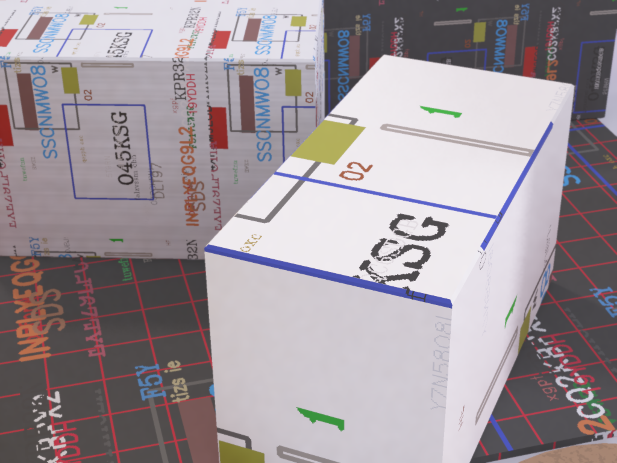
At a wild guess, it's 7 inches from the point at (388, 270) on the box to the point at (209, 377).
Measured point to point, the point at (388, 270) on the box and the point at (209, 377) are 4 inches apart.
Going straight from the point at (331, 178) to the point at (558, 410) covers 4 inches.
